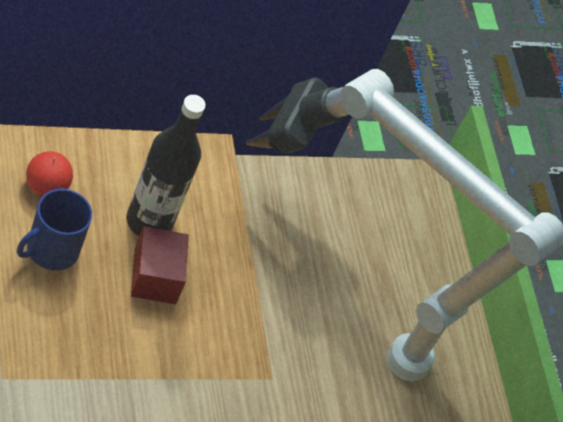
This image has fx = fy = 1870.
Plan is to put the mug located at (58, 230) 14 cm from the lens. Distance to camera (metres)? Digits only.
2.87
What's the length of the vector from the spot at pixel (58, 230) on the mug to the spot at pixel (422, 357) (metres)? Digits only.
0.59
